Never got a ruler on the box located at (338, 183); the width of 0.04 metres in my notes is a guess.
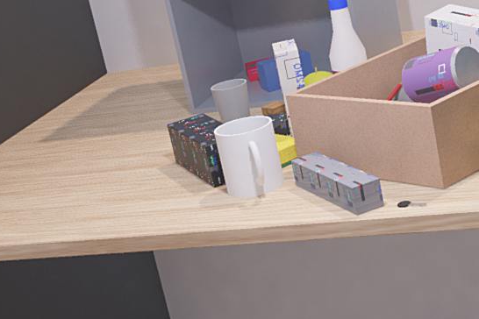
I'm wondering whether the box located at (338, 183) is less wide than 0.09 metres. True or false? true
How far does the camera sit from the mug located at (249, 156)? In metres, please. Roughly 1.77 metres.
